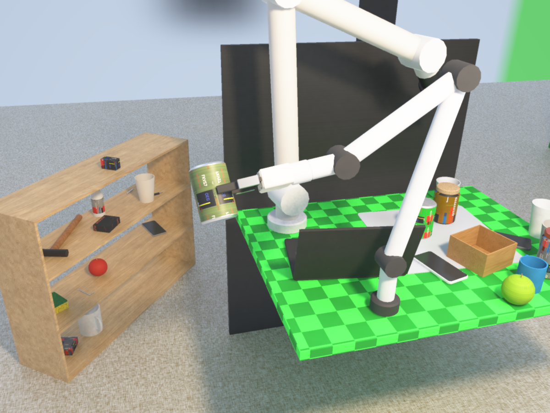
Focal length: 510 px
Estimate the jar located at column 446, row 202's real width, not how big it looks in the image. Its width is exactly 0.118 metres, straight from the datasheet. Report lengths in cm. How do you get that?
Physical size ~ 11.8 cm, as given
So the width is 11.8 cm.
